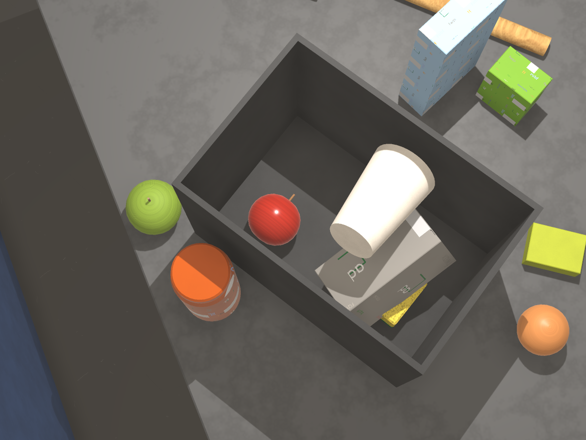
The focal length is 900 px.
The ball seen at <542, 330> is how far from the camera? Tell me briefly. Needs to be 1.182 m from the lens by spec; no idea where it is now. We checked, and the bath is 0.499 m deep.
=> About 0.998 m from the camera.
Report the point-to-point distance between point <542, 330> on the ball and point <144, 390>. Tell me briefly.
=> approx 0.859 m
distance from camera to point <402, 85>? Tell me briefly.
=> 1.093 m or so.
